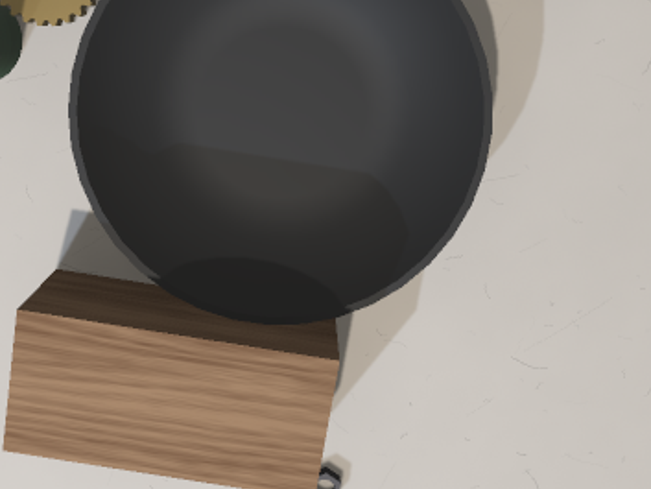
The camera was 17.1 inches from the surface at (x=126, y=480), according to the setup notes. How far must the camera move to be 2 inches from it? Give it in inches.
15.1 inches
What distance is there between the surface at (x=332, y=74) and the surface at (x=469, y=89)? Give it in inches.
2.1 inches
